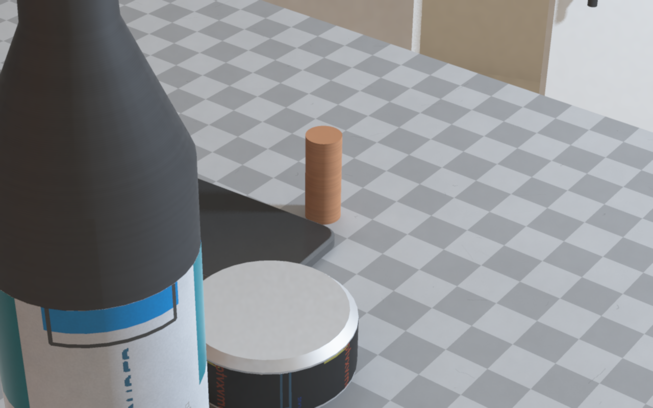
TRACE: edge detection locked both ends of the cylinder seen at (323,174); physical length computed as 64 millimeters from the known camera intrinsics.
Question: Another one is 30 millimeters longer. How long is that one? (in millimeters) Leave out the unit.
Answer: 94

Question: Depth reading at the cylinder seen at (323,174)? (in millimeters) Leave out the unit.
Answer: 839

